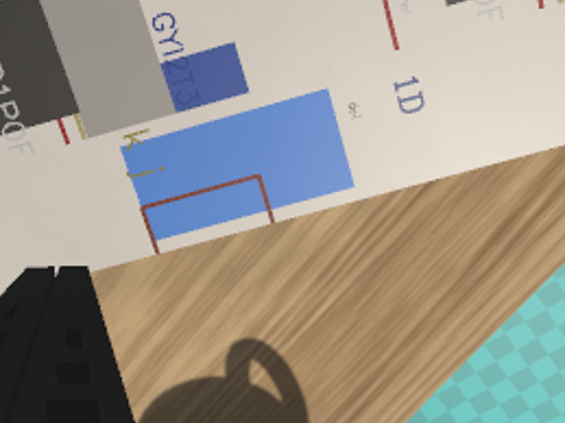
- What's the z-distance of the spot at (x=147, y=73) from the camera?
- 38.9 cm.
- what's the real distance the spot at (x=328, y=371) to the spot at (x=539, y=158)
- 13.4 cm.
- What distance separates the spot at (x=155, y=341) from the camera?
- 43.9 cm.
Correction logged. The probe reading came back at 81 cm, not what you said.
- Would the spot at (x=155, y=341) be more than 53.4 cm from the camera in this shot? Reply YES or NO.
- YES.
